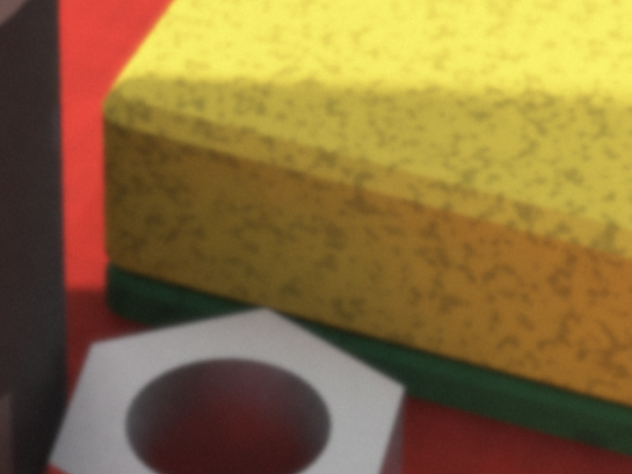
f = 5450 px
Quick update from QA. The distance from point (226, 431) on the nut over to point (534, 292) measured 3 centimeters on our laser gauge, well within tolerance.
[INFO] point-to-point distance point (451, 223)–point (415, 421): 2 centimeters
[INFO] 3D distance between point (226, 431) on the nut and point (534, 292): 3 centimeters
